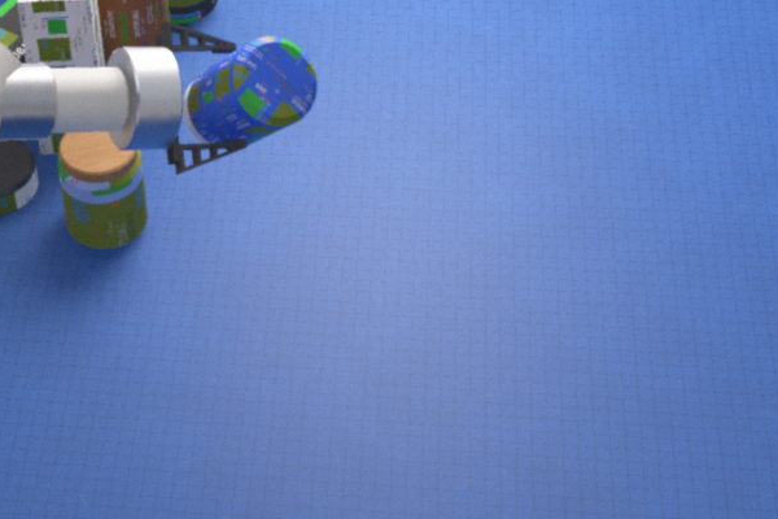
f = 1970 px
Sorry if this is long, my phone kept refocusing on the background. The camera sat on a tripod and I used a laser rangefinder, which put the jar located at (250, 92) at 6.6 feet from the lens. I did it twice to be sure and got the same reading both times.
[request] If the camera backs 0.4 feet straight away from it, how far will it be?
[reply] That would be 7 feet.
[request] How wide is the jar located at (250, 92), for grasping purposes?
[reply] 0.3 feet
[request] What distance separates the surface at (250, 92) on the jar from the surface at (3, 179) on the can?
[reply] Straight line: 2 feet.
